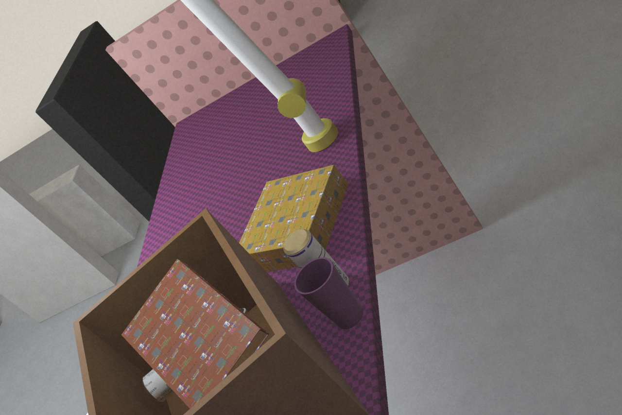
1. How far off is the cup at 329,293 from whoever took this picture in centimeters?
107.6 cm
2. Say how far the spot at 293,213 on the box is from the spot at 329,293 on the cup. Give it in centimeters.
30.4 cm
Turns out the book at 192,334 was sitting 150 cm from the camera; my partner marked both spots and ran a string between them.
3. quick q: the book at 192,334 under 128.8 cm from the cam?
no
